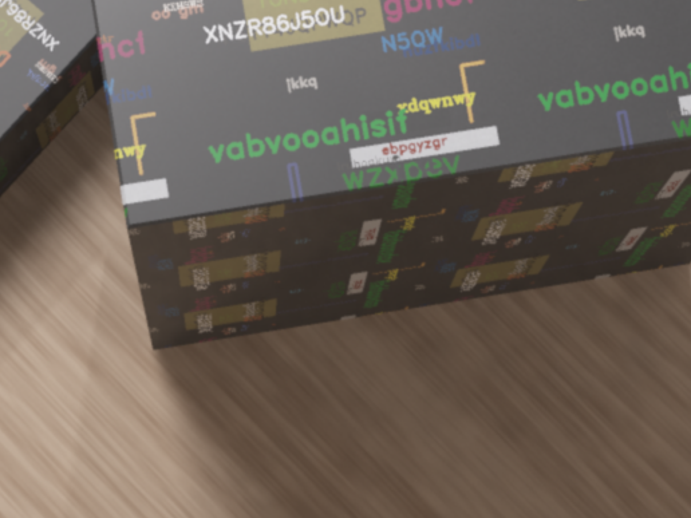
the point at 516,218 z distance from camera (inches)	27.7
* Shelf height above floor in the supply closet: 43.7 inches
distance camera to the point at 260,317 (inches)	31.3
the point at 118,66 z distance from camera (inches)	25.1
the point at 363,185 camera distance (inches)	25
